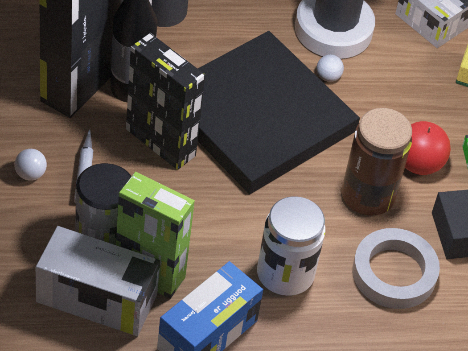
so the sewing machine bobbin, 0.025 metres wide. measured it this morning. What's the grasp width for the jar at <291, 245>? 0.08 metres
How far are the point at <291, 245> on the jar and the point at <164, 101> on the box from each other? 0.28 metres
